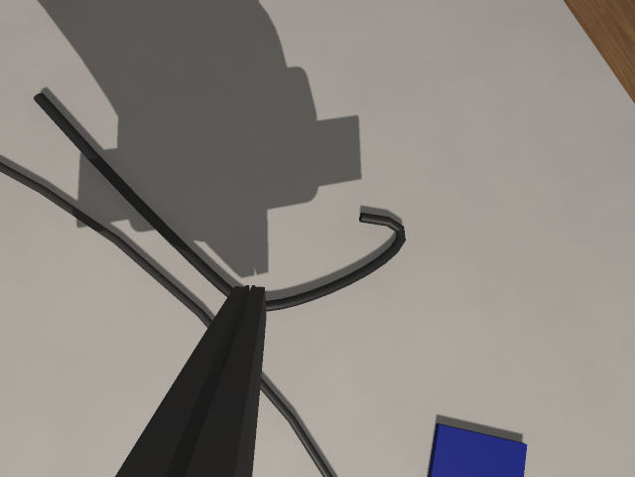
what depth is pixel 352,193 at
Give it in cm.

20.8 cm.

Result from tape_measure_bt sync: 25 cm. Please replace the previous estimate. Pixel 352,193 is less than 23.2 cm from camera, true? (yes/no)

No.

